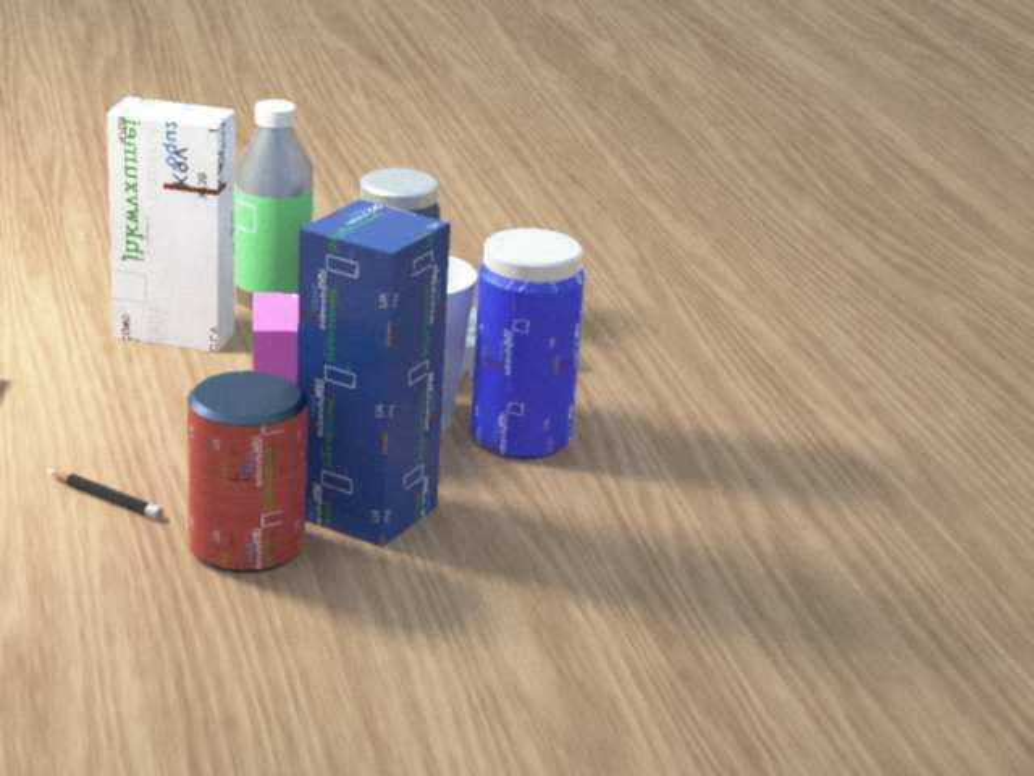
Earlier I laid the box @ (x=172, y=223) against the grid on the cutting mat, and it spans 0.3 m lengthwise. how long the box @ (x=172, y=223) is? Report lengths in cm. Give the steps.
True size ≈ 30.0 cm (your figure)
Answer: 30.0 cm
